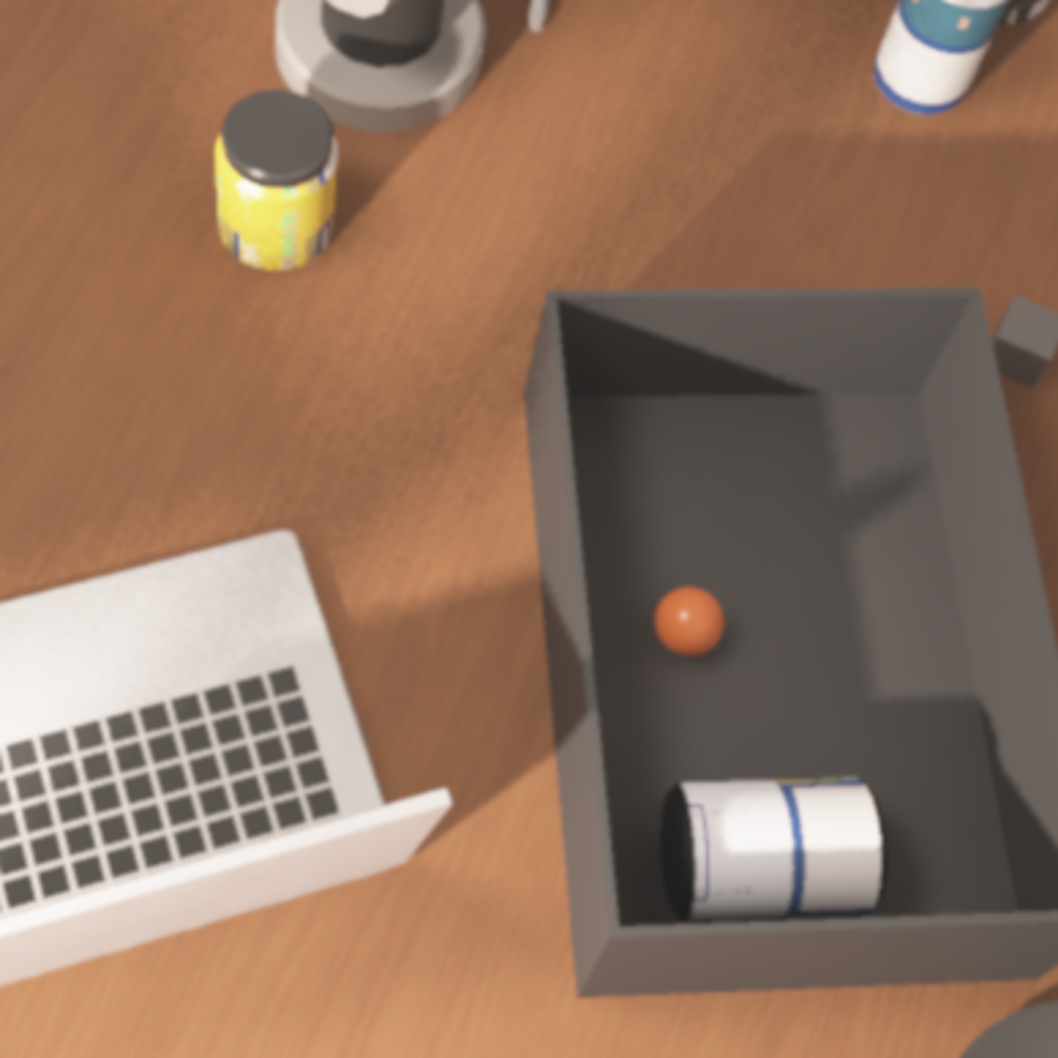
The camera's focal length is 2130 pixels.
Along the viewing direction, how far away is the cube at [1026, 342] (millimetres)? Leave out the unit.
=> 1351
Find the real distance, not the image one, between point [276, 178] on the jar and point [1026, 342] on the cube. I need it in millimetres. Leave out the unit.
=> 484
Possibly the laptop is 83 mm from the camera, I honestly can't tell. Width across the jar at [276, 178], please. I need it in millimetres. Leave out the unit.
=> 70
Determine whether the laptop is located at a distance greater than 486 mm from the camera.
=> yes
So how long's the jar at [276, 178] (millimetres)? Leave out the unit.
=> 115
